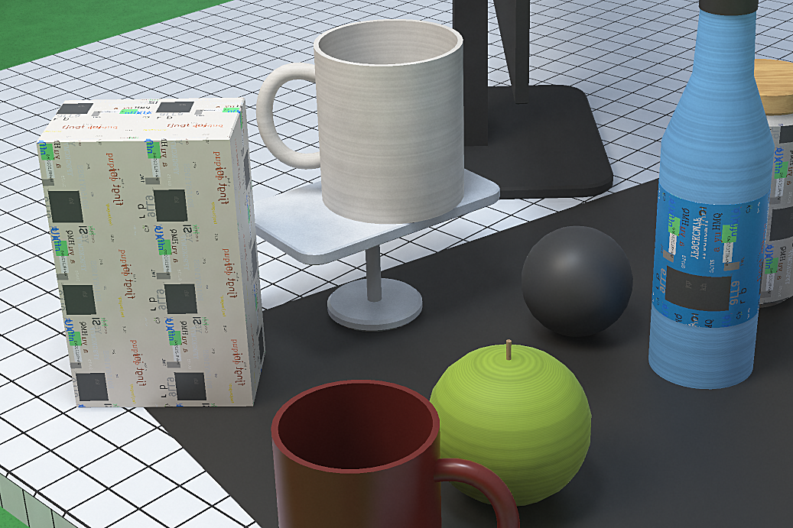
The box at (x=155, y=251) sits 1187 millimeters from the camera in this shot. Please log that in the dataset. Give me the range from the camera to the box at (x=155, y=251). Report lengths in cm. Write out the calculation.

Depth ≈ 118.7 cm, as given
There's nothing to calculate: the depth is 118.7 cm.
